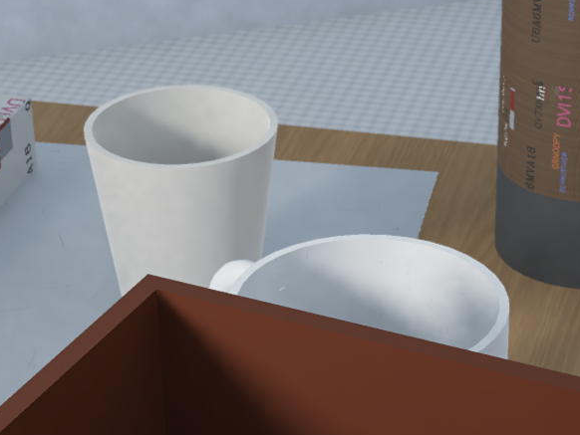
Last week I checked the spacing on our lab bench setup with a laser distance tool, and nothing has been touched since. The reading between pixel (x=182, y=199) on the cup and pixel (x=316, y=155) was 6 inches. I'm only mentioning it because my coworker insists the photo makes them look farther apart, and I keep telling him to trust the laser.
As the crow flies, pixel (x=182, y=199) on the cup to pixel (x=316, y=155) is 6 inches.
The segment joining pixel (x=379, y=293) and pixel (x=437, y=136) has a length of 71 inches.
